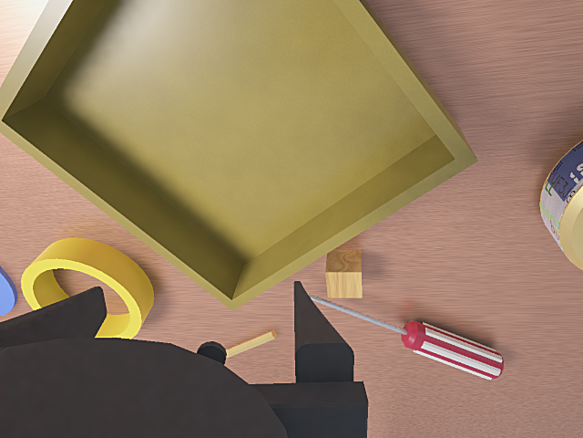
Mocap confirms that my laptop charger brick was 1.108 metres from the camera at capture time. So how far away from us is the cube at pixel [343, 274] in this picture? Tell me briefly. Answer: Its depth is about 0.252 metres.
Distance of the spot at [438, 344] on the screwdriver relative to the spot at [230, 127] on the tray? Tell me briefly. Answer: Around 0.21 metres, point to point.
